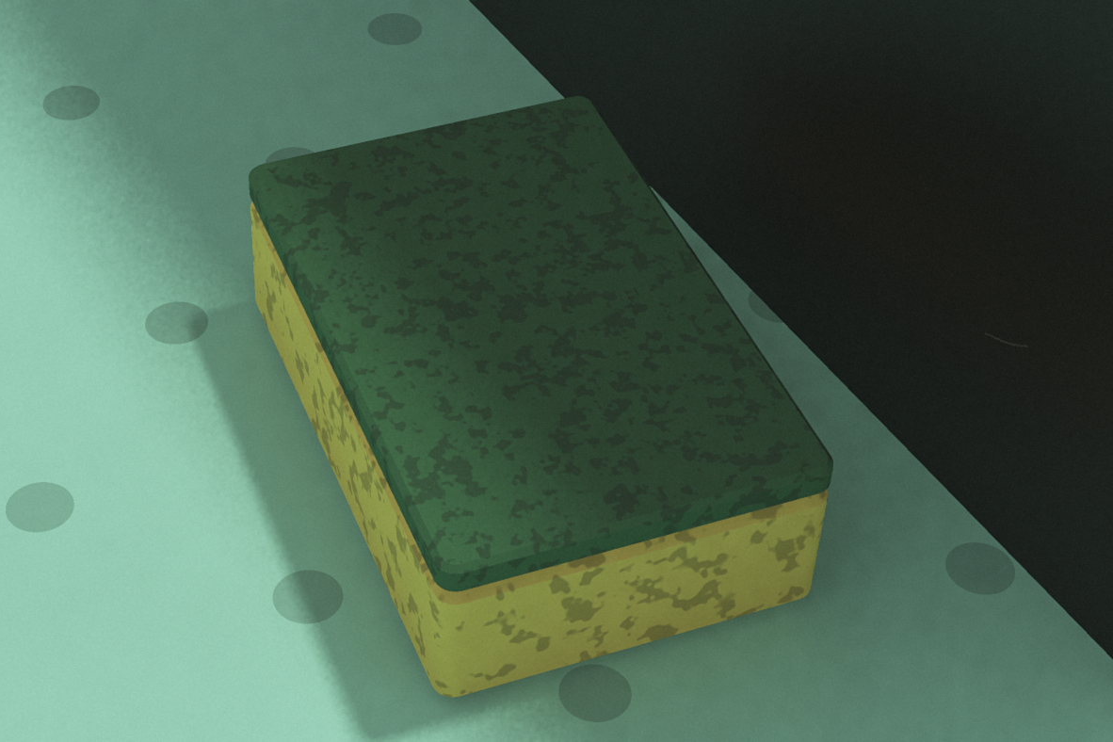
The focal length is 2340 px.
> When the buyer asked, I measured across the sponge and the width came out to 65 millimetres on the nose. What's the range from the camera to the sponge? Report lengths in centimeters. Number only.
33.9
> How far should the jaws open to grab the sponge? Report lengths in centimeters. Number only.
6.5
